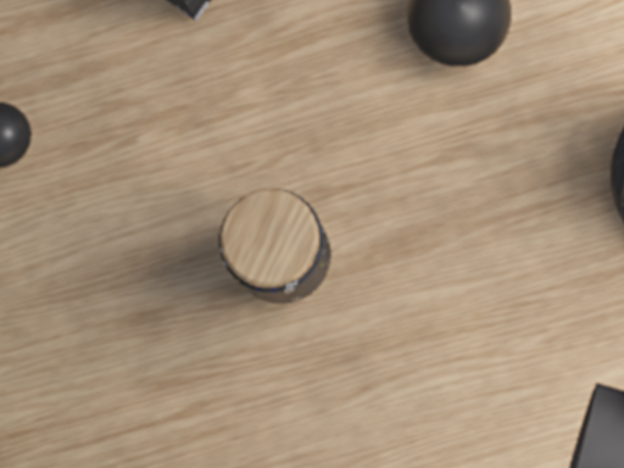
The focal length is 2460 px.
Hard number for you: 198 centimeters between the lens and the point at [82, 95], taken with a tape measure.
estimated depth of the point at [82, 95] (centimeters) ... 198
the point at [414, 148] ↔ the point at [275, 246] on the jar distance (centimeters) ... 20
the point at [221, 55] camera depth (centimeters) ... 198
